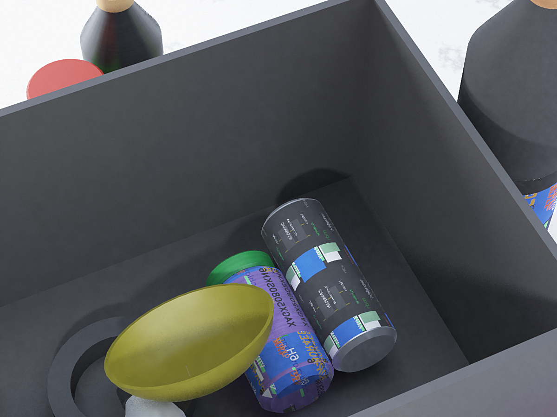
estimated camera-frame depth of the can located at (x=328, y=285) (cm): 90.8
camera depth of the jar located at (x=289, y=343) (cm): 89.2
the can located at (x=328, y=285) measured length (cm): 14
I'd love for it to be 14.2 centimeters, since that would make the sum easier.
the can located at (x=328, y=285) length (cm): 14
